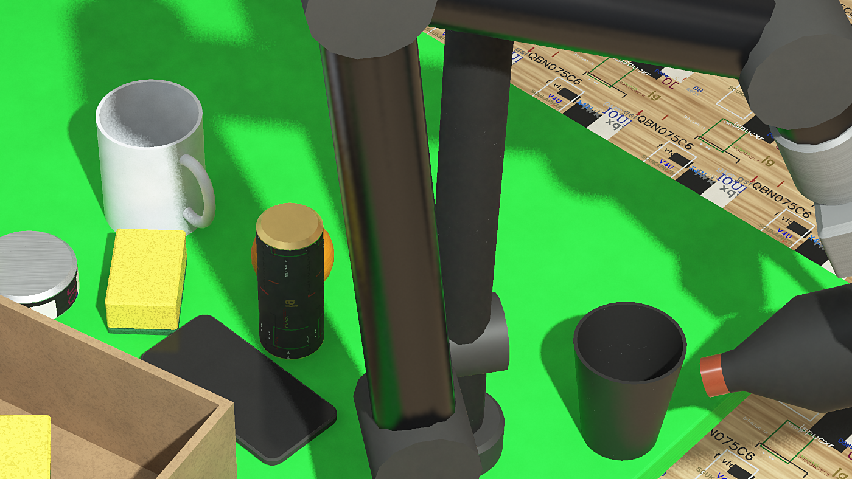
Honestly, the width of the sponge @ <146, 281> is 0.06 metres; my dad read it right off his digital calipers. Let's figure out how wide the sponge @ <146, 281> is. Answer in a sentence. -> The width across the sponge @ <146, 281> works out to 0.06 metres.
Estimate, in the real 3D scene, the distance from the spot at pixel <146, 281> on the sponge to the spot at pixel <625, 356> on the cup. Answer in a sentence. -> The direct distance between the spot at pixel <146, 281> on the sponge and the spot at pixel <625, 356> on the cup works out to 0.39 metres.
